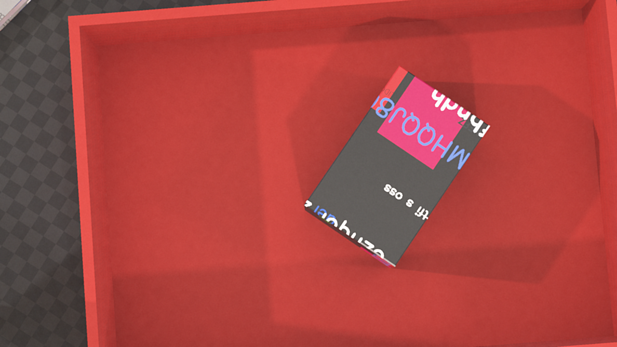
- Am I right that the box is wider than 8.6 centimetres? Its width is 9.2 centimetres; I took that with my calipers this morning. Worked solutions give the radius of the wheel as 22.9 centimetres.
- yes
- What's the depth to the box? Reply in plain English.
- The camera is 102.7 centimetres from the box.
